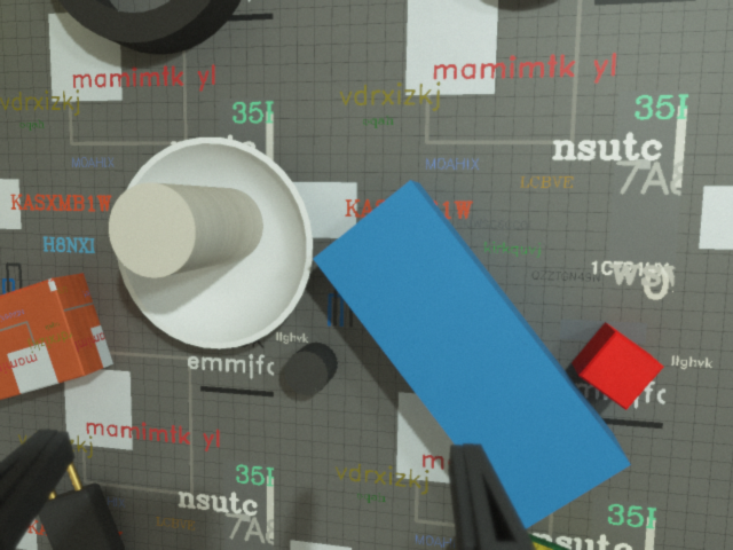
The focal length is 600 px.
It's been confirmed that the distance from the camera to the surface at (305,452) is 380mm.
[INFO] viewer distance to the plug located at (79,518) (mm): 399
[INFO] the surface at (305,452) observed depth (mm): 380
